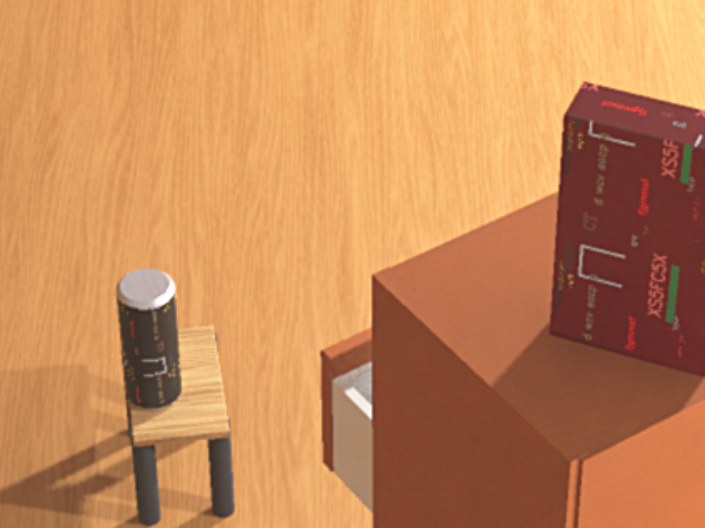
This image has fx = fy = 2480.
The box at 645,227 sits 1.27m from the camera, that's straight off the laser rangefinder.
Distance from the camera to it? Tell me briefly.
1.27m, going by the figure you gave.
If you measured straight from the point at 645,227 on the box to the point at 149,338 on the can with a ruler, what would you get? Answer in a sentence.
It comes to 0.73m.
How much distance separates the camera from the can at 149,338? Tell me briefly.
1.93m.
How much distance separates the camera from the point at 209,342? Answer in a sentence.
It's 2.05m away.
